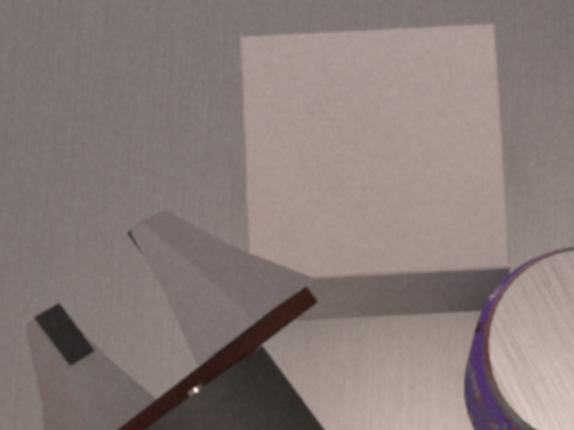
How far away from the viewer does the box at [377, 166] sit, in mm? About 644mm.
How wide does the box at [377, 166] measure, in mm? About 102mm.
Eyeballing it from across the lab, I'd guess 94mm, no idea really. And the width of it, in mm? About 102mm.
